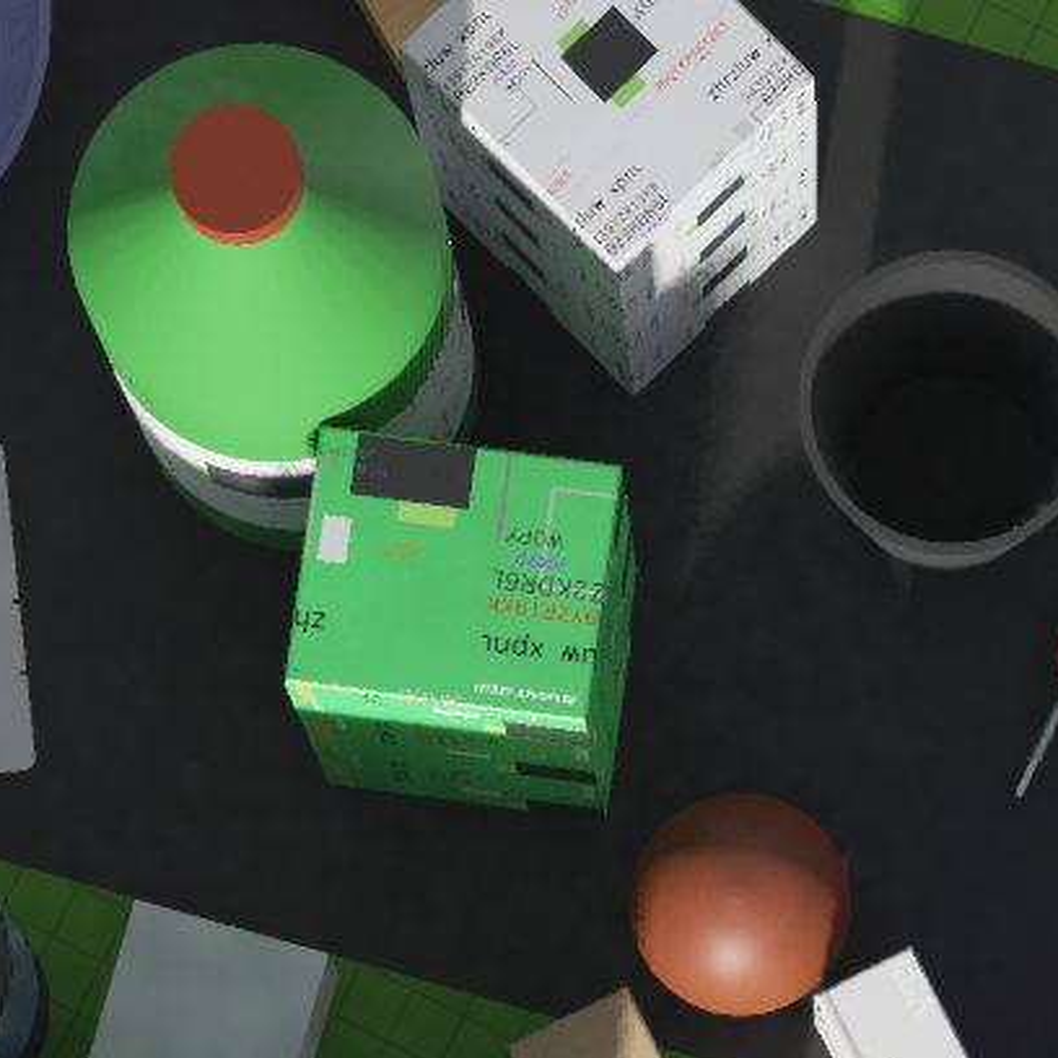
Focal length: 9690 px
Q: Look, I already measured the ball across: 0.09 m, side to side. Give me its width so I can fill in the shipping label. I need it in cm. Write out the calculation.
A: True size = 9.0 cm (given)
So the width is 9.0 cm.
